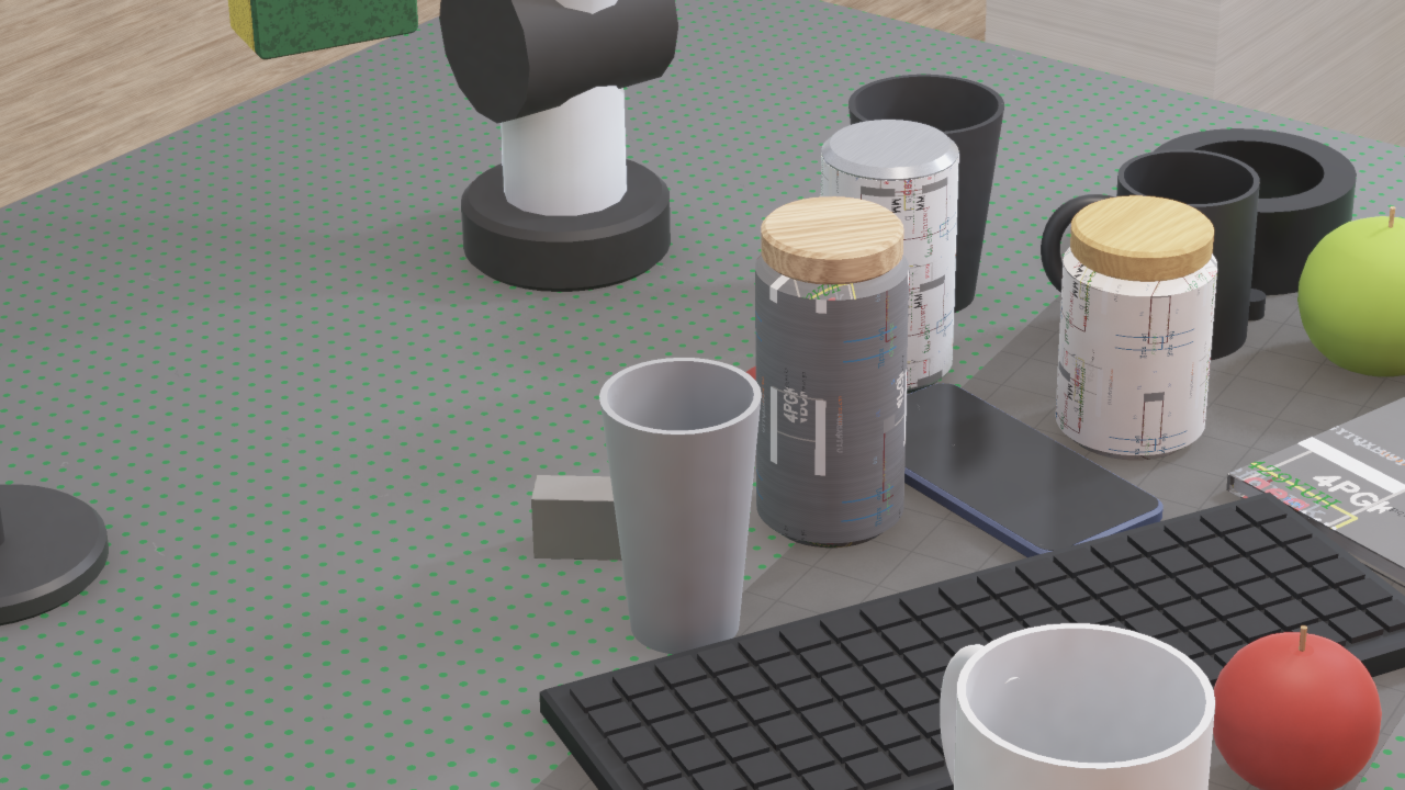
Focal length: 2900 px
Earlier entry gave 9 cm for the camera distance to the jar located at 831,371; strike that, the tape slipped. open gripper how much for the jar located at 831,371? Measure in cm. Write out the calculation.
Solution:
Depth ≈ 126.7 cm
Endpoints: (755, 371), (906, 371)
Size in the image = 906 − 755 = 151 px
Physical size = depth × size in the image ÷ focal length = 126.7 × 151 ÷ 2900 = 6.6 cm
